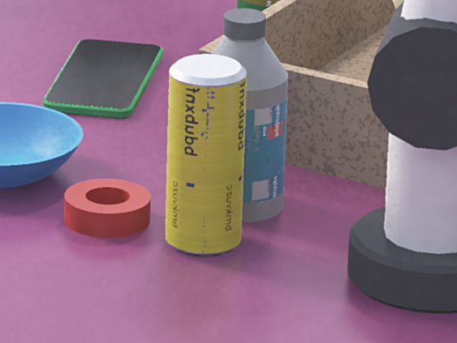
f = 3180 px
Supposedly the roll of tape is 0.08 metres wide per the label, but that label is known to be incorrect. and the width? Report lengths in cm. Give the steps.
Distance: about 225.0 cm
Edges: (64, 208), (150, 208)
Span in pixels = 150 - 64 = 86 px
Real span = distance * span in pixels / focal length = 225.0 * 86 / 3180 = 6.1 cm
